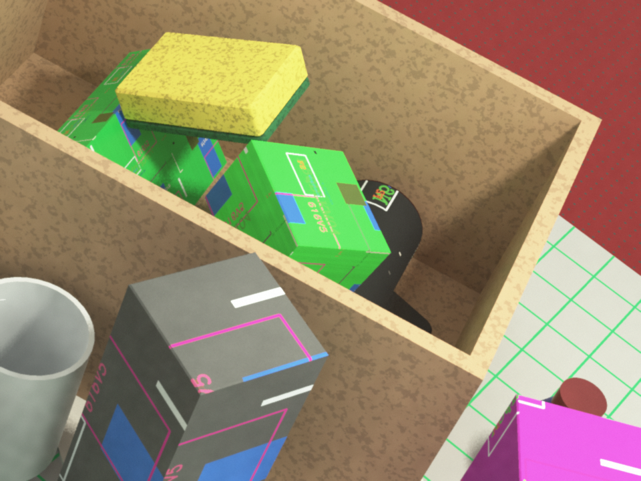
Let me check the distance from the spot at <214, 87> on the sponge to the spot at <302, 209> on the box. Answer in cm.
9.6
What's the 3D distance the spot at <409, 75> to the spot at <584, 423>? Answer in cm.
32.4
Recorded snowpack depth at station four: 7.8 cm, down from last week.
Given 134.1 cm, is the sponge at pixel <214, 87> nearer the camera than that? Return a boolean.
True
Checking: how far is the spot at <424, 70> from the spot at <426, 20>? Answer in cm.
180
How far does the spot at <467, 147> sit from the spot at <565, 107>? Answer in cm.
7.4
